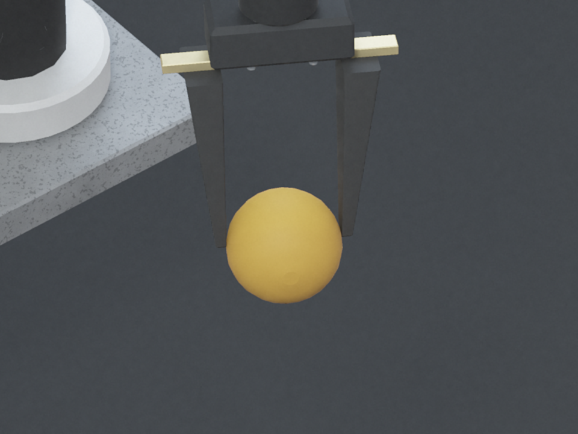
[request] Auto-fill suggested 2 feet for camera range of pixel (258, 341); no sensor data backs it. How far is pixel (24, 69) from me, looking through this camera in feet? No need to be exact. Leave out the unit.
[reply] 7
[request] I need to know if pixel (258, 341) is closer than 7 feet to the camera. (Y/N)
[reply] N
